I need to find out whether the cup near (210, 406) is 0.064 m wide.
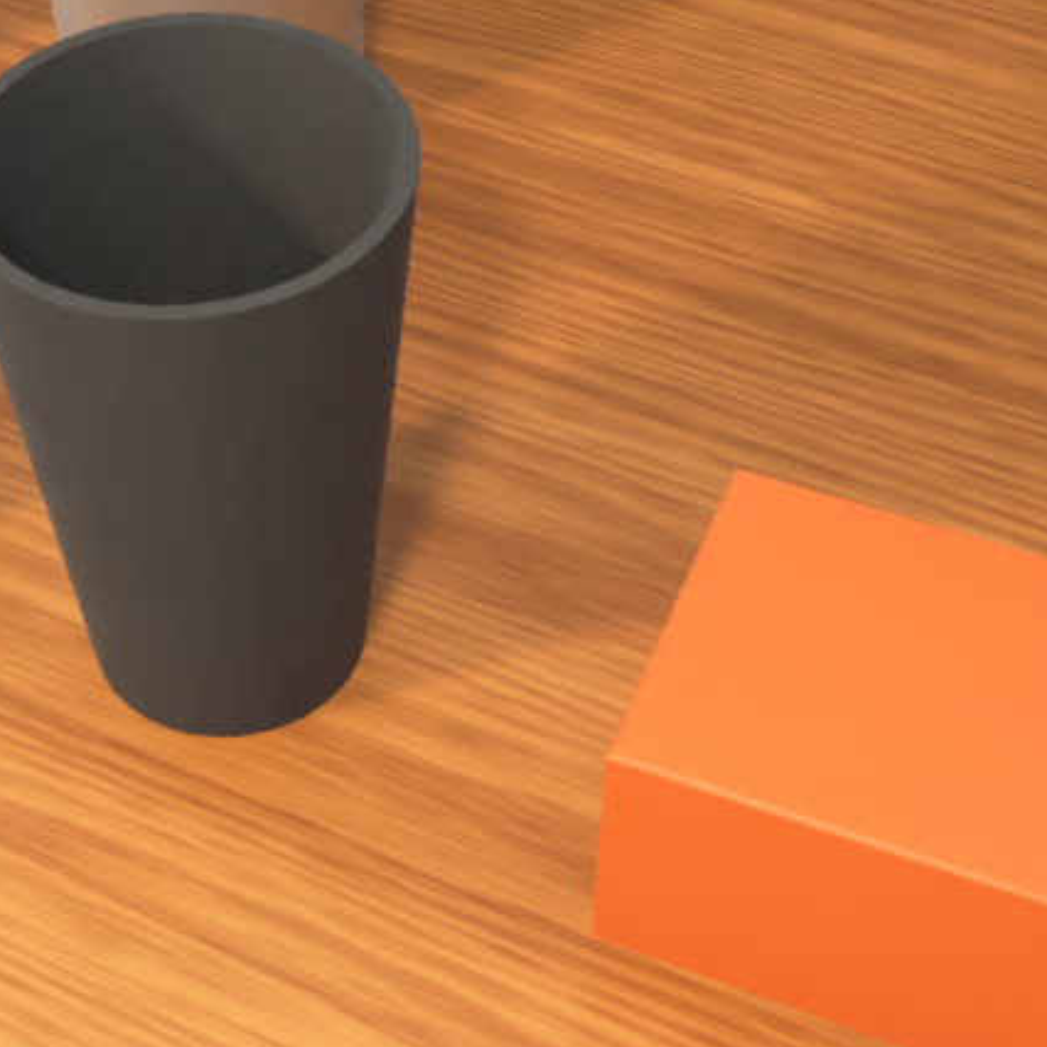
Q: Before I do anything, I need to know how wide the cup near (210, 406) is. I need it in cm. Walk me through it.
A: Distance from the camera ≈ 37.3 cm
Edge pixels: (23, 432), (405, 305)
Size in pixels = √((405 - 23)² + (432 - 305)²) = 403 px
Focal length ≈ 2360 px
True size = distance from the camera × size in pixels / focal length = 37.3 × 403 / 2360 = 6.4 cm
